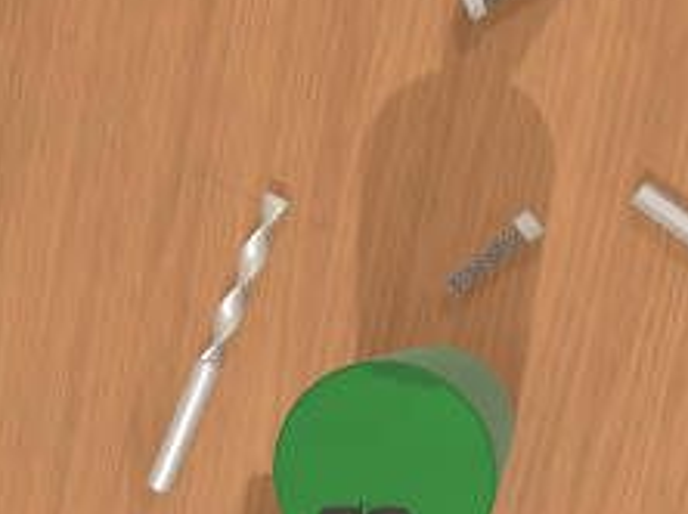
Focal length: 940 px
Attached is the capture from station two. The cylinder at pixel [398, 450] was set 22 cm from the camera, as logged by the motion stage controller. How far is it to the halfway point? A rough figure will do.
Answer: 11 cm
